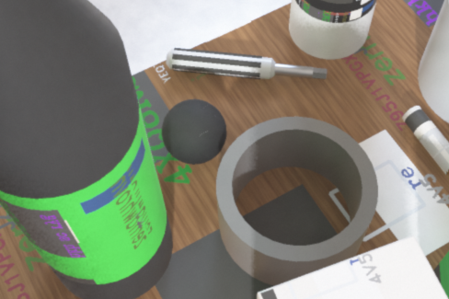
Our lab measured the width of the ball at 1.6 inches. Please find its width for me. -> The width of the ball is 1.6 inches.
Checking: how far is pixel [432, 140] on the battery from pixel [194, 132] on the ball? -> As the crow flies, pixel [432, 140] on the battery to pixel [194, 132] on the ball is 6.3 inches.
